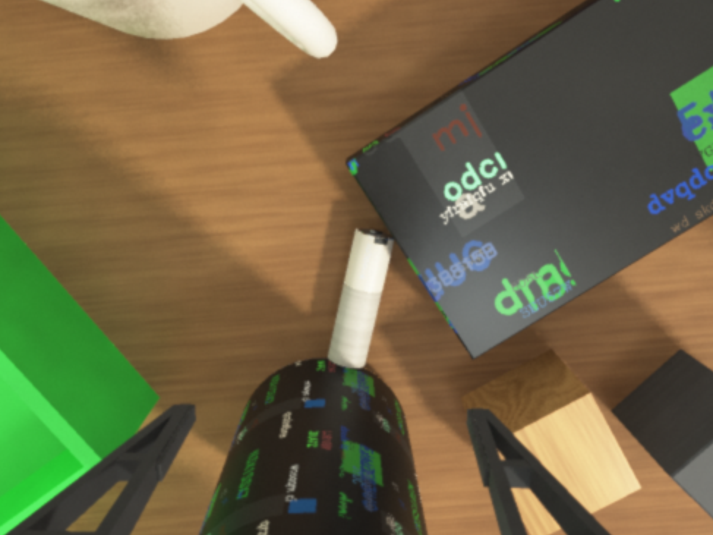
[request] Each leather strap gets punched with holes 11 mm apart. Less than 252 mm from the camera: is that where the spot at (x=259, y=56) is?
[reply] Yep.
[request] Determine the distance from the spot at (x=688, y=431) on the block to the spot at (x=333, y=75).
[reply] About 172 mm.
